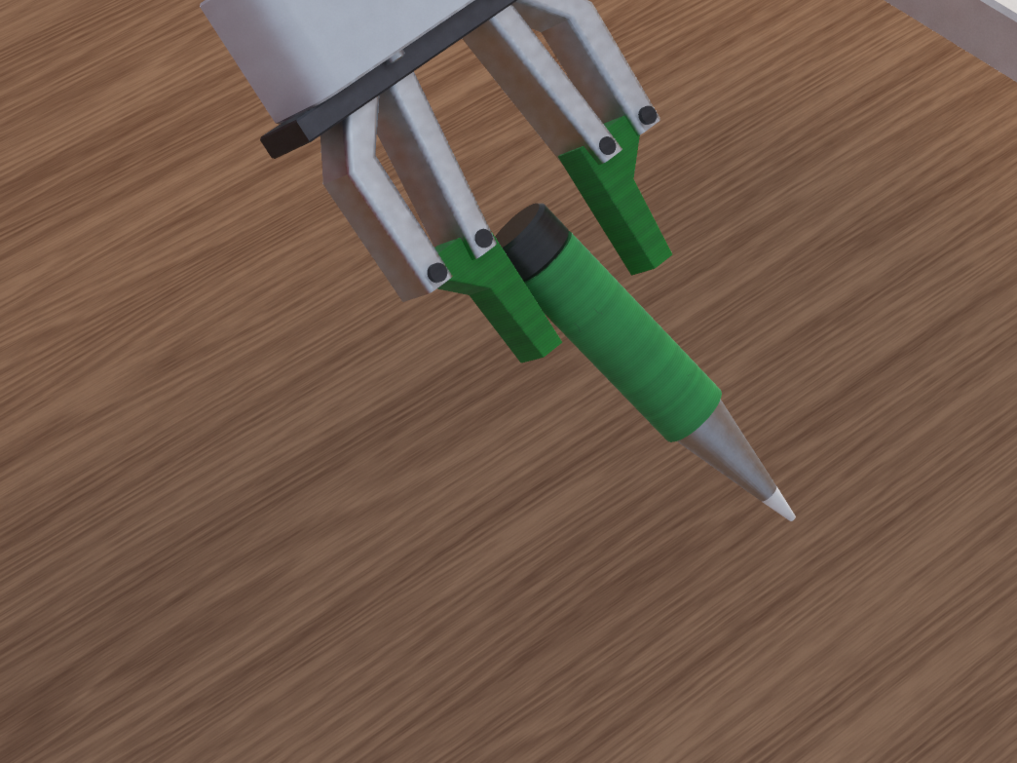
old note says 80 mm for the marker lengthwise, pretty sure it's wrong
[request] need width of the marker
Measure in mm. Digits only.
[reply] 18
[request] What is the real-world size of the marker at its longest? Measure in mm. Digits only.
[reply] 106
